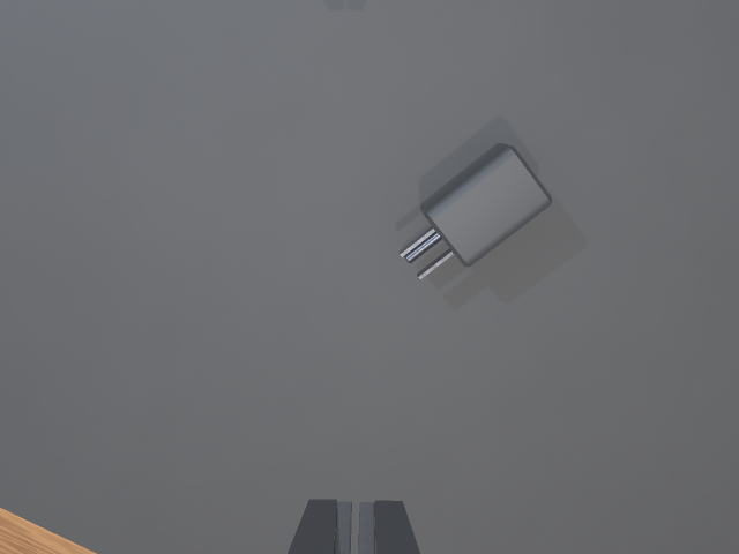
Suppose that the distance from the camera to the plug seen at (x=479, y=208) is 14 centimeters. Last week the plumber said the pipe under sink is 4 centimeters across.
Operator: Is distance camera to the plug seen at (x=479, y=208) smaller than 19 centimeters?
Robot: Yes
